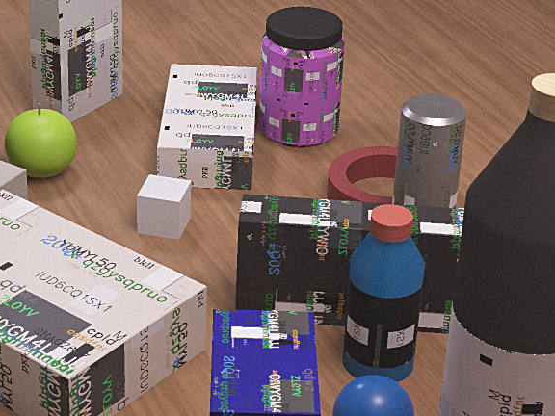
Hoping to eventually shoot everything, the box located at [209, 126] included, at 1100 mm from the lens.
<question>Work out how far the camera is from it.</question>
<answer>1354 mm</answer>
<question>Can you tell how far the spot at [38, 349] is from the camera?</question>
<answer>1026 mm</answer>
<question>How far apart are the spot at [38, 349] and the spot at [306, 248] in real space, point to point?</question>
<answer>225 mm</answer>
